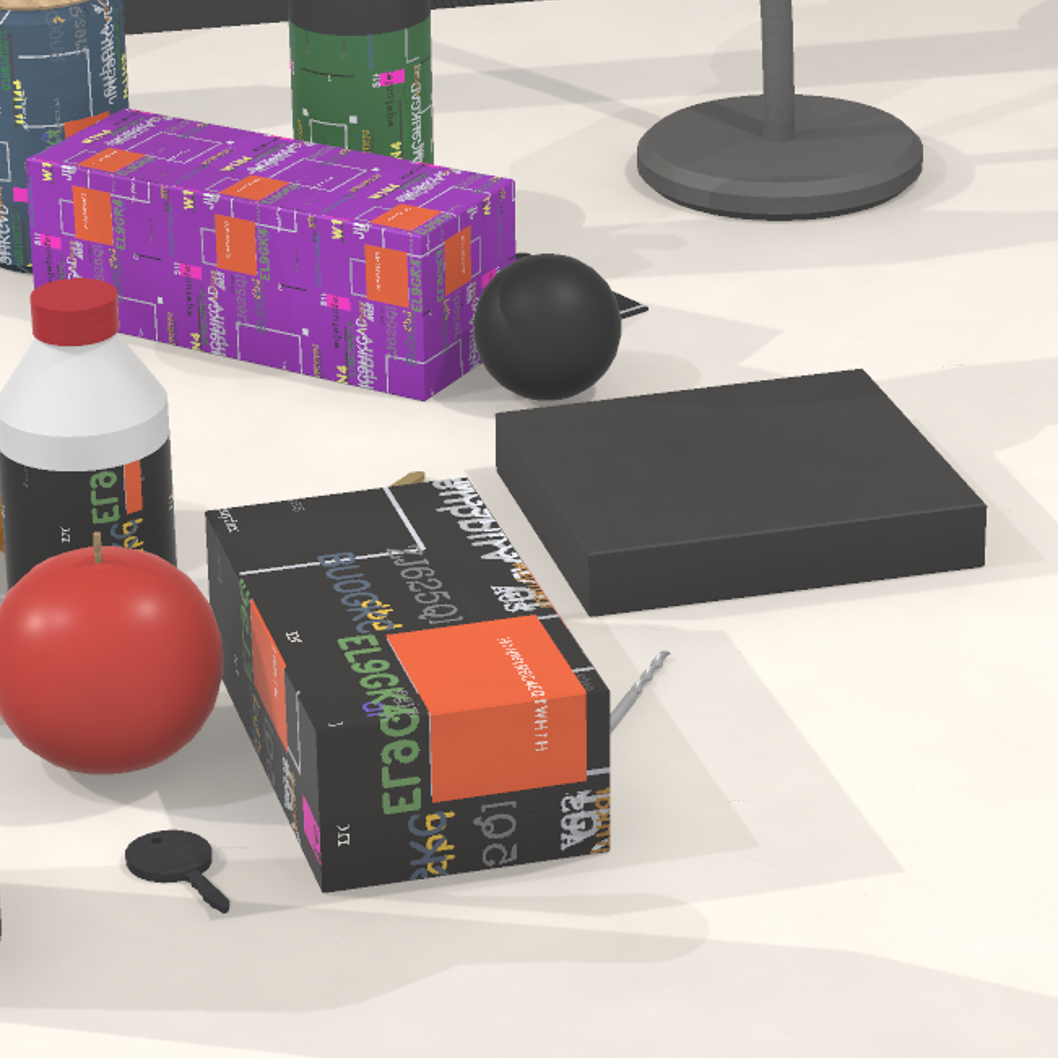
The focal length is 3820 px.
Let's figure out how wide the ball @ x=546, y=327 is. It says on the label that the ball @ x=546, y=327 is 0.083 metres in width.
0.083 metres
